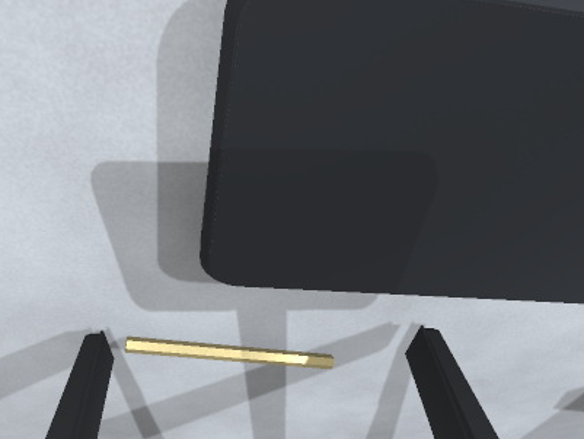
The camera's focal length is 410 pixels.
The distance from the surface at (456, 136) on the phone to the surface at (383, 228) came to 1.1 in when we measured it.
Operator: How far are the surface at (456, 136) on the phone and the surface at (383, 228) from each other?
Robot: 1.1 in
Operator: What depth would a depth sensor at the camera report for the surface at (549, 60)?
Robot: 3.2 in
